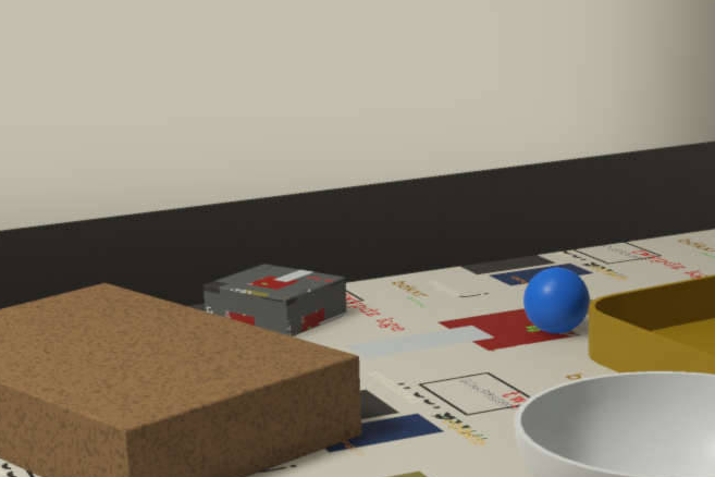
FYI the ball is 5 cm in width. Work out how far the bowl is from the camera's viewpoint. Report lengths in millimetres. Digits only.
1009
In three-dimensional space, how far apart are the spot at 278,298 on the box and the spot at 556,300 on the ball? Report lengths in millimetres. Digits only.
219
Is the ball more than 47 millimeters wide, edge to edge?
Yes.
